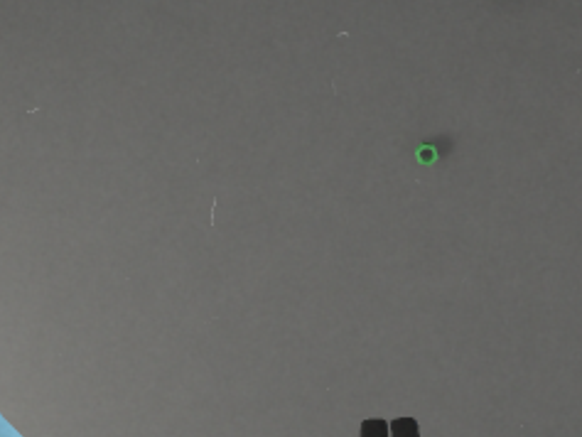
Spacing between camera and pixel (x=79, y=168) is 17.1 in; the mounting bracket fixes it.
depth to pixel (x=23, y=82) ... 16.2 in
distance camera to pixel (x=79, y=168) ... 17.1 in
